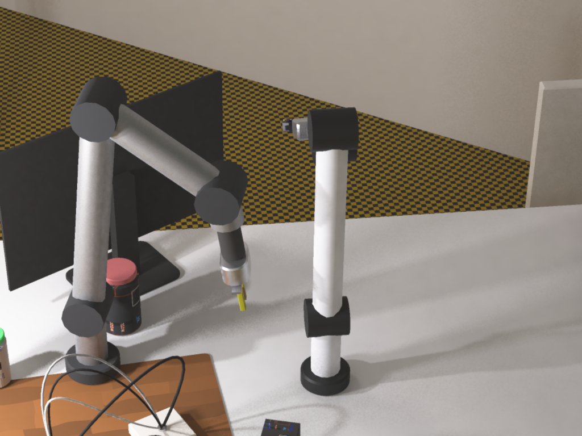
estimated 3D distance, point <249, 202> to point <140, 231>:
4.5 ft
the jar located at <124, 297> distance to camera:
11 ft
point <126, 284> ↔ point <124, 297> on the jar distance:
0.1 ft
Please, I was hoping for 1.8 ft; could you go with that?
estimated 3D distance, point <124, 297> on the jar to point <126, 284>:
0.1 ft
